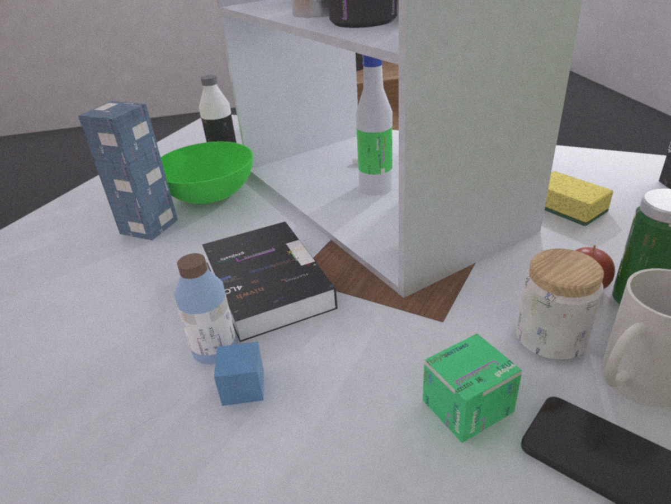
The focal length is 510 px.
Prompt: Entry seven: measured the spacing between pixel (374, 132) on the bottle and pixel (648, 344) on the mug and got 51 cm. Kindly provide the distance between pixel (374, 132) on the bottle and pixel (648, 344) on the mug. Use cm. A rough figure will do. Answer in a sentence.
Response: As the crow flies, pixel (374, 132) on the bottle to pixel (648, 344) on the mug is 51 cm.

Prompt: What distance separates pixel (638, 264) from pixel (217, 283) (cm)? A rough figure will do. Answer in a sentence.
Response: Measured point to point, pixel (638, 264) and pixel (217, 283) are 48 cm apart.

